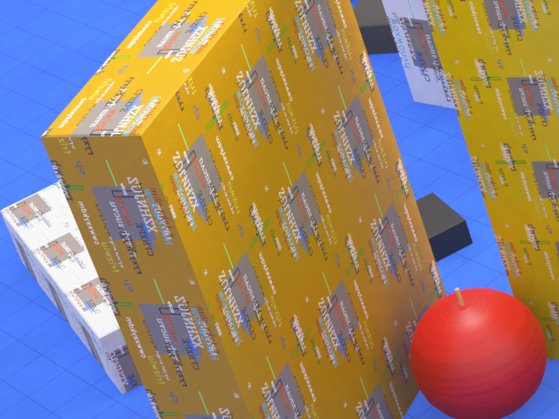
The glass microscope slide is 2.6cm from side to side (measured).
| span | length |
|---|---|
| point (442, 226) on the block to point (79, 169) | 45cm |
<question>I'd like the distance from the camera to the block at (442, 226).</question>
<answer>Roughly 181cm</answer>
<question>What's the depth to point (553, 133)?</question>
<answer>Roughly 155cm</answer>
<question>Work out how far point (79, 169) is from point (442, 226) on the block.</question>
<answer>45cm</answer>
